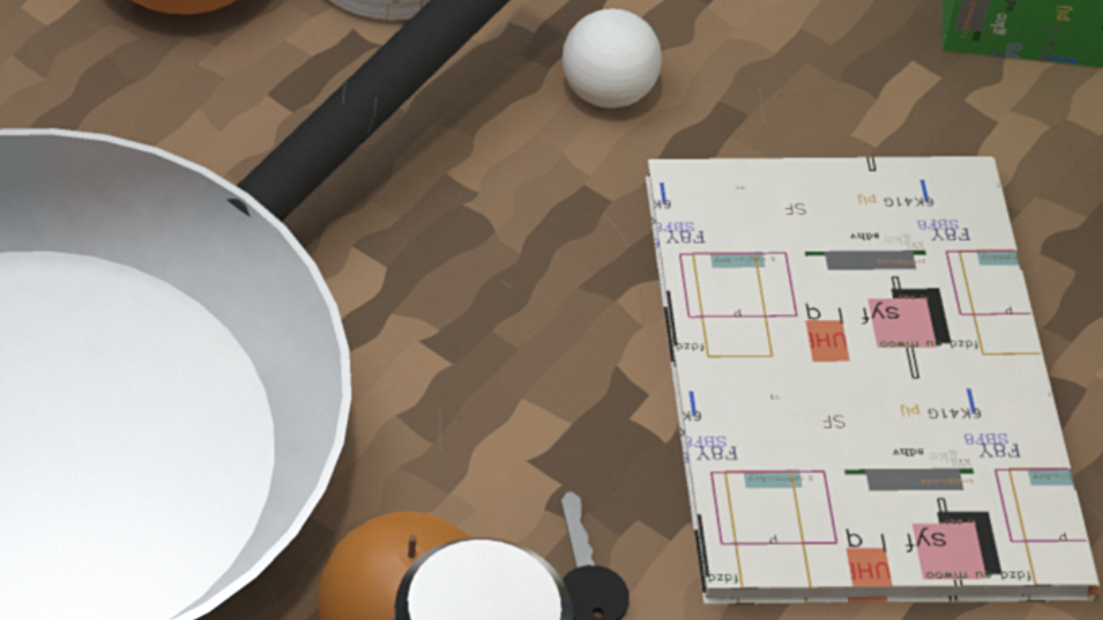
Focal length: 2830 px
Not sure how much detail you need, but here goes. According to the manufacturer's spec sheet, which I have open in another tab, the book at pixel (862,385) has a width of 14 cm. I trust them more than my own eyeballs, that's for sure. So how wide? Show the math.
Real size = 14.0 cm (given)
So the width is 14.0 cm.
